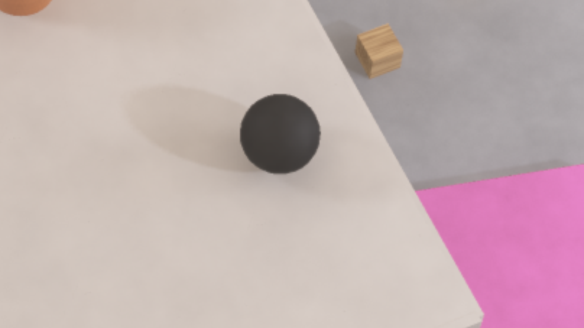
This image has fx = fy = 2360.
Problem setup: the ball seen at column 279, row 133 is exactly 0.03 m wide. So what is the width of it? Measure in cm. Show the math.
True size = 3.0 cm (your figure)
There's nothing to calculate: the width is 3.0 cm.
